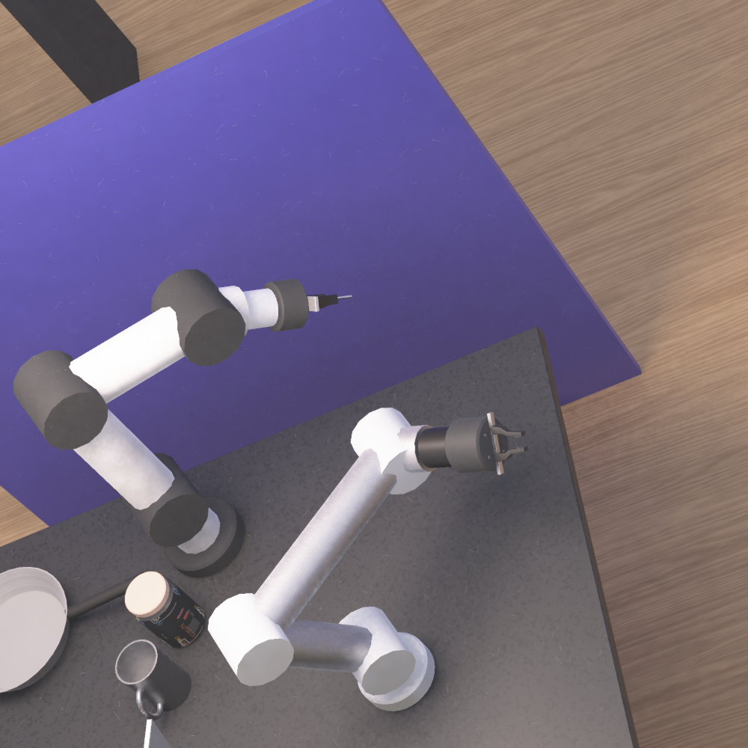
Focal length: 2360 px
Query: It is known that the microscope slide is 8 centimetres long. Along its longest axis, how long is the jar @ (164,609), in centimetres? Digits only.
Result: 15
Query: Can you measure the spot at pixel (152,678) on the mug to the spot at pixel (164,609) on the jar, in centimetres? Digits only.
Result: 12
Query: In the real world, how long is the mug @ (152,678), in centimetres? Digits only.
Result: 13
